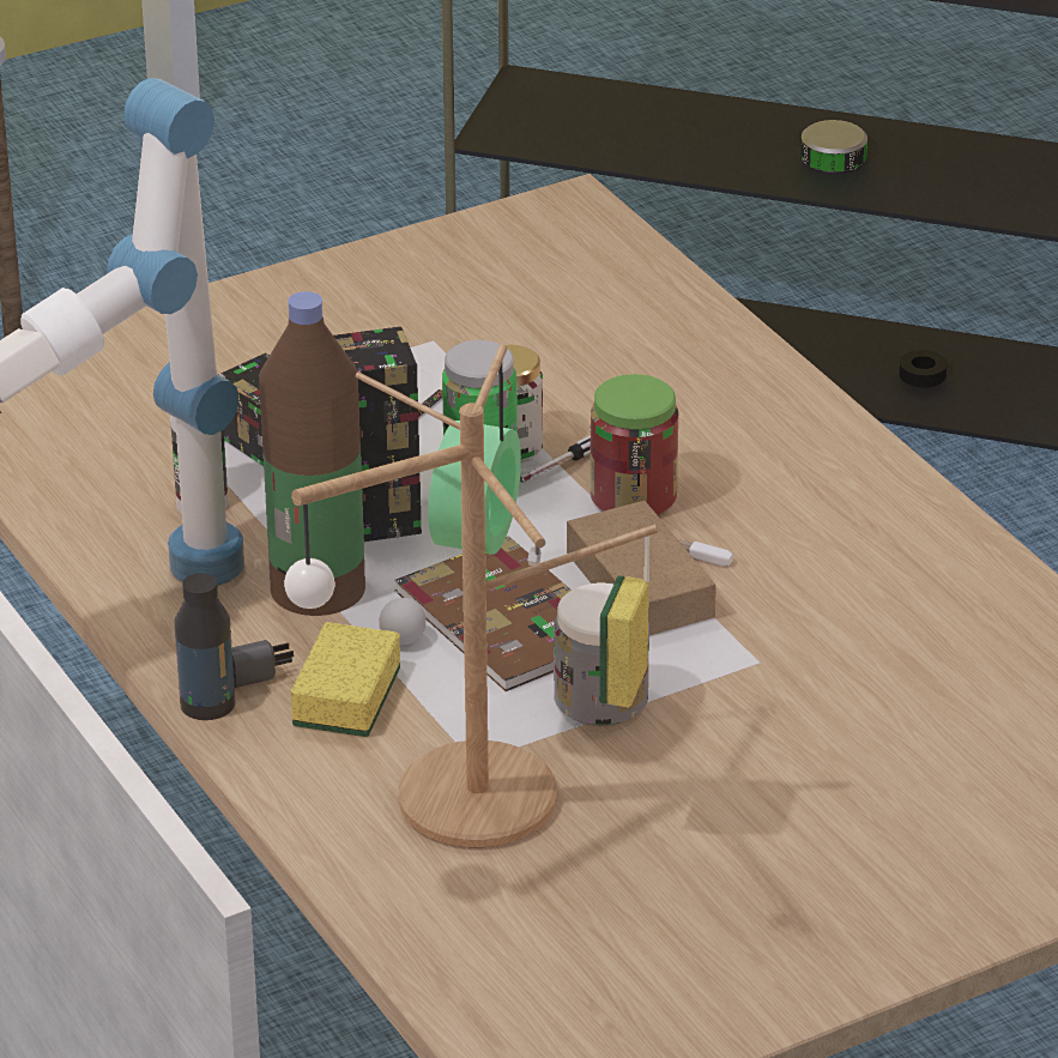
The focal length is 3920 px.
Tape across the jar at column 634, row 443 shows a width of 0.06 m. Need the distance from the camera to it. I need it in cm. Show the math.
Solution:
Real span ≈ 6.0 cm (your figure)
Edge pixels: (591, 443), (678, 445)
Apparent span = √((678 - 591)² + (445 - 443)²) = 87 px
Distance = focal length × real span / apparent span = 3920 × 6.0 / 87 = 270.3 cm
